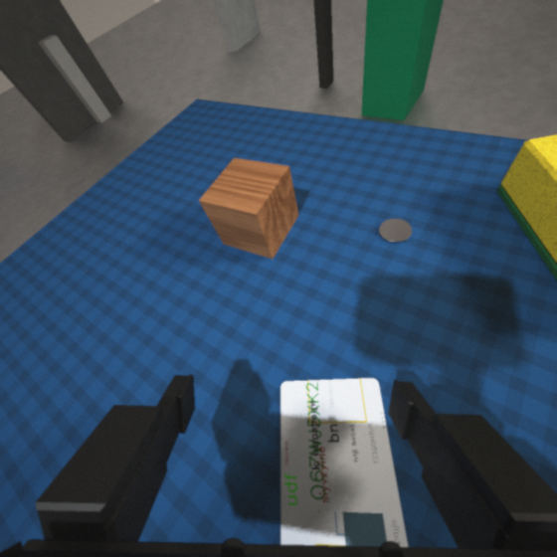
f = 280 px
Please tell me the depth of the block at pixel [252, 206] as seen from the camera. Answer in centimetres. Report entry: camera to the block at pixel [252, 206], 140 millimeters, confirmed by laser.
14
